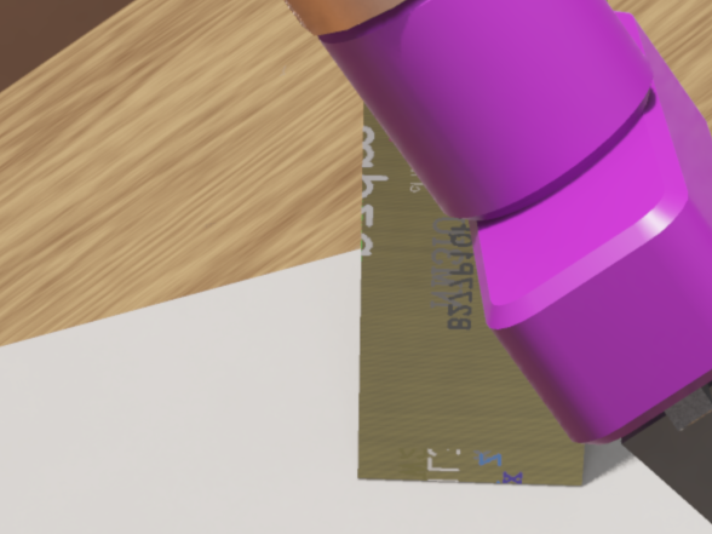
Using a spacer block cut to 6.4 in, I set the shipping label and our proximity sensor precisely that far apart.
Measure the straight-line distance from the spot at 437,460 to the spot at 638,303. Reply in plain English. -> The Euclidean distance from the spot at 437,460 to the spot at 638,303 measures 20.7 in.
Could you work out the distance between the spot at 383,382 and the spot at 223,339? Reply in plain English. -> From the spot at 383,382 to the spot at 223,339 it is 3.4 in.
